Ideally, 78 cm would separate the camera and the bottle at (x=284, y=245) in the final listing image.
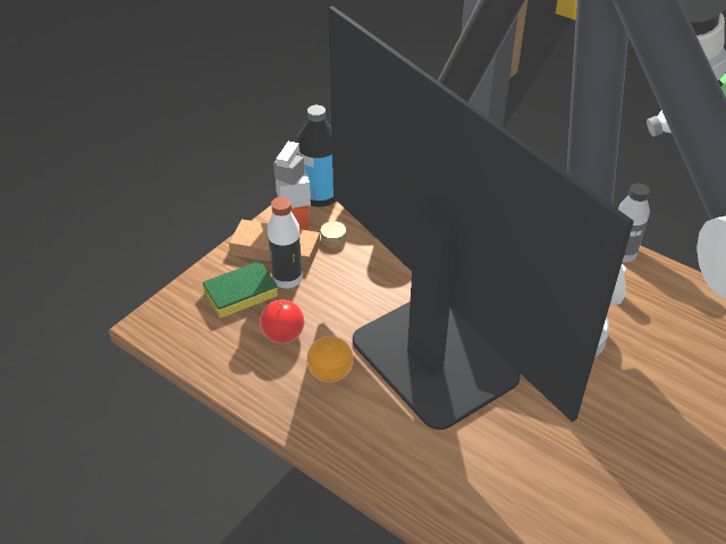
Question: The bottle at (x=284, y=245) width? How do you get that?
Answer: Distance ≈ 136.1 cm
Edges: (269, 243), (300, 241)
Apparent size = √((300 - 269)² + (243 - 241)²) = 31 px
Focal length ≈ 880 px
Physical size = distance × apparent size / focal length = 136.1 × 31 / 880 = 4.8 cm
